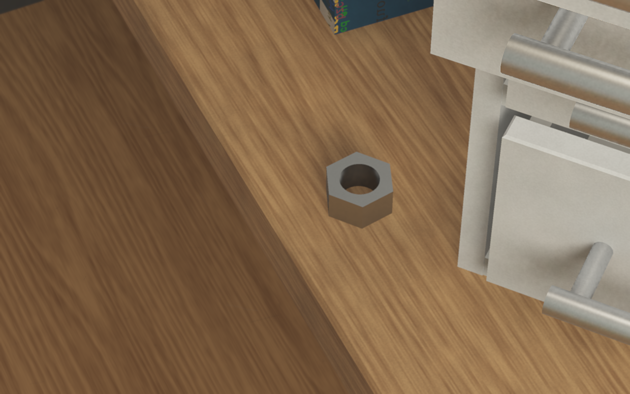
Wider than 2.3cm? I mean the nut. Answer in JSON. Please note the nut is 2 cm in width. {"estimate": false}
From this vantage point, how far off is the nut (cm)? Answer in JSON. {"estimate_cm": 61}
